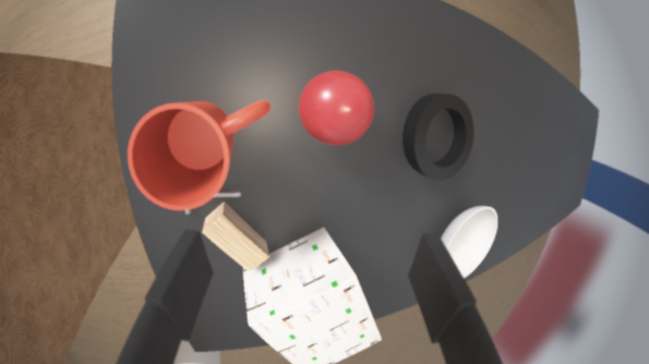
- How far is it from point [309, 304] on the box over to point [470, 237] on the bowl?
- 349 mm.
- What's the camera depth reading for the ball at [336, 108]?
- 180 mm.
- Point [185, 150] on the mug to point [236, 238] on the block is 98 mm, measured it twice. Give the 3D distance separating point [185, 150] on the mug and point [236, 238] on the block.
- 98 mm.
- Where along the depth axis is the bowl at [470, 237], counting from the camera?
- 399 mm.
